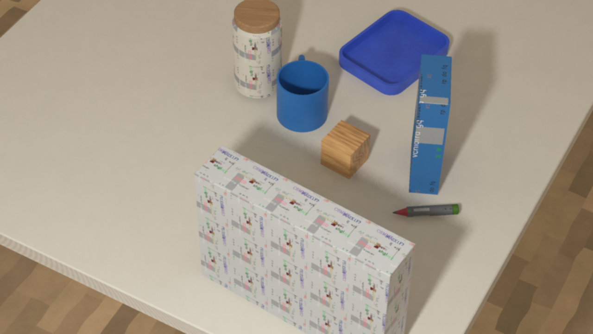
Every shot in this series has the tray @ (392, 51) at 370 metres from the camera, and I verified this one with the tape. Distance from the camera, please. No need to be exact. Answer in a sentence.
370 metres can't be right. It looks like about 2 metres.
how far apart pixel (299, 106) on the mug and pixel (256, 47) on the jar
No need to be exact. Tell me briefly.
Straight line: 0.1 metres.
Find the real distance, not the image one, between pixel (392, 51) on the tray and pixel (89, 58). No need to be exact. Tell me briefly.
Close to 0.5 metres.
